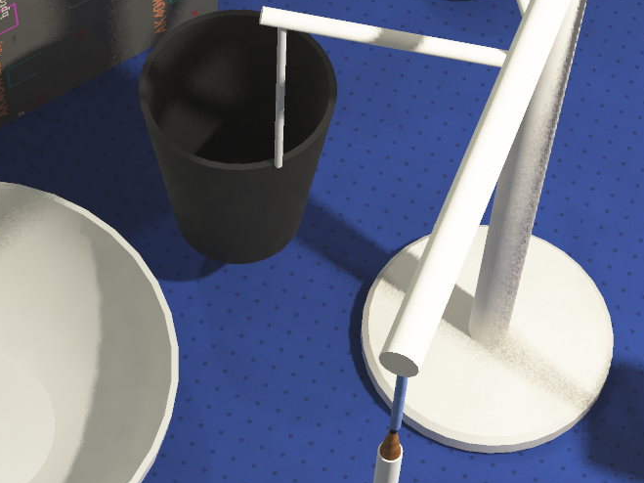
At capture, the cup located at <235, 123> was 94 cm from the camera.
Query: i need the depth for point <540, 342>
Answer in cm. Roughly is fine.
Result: 95
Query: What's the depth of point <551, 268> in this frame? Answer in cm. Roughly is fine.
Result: 98
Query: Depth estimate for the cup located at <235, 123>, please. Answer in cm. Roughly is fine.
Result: 94
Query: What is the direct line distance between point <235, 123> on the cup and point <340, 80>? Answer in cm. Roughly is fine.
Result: 12
